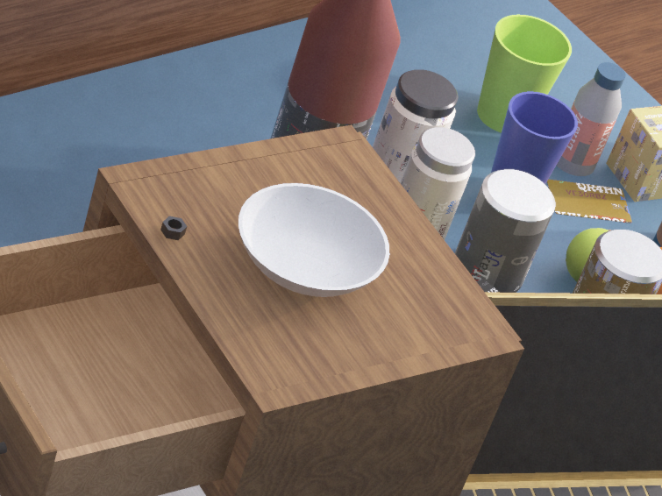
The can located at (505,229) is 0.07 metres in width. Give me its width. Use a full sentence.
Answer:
The true width of the can located at (505,229) is 0.07 metres.
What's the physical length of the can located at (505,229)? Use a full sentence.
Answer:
The overall length of the can located at (505,229) works out to 0.11 metres.
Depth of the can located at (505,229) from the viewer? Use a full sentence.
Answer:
The camera depth at the can located at (505,229) is 2.16 metres.
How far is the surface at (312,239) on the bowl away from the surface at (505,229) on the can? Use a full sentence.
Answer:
In the real scene, the surface at (312,239) on the bowl and the surface at (505,229) on the can are separated by 0.48 metres, point to point.
